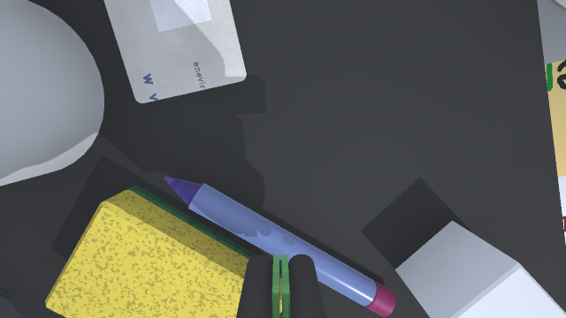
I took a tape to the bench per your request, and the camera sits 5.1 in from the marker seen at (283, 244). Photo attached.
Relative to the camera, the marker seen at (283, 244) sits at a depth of 5.1 in.
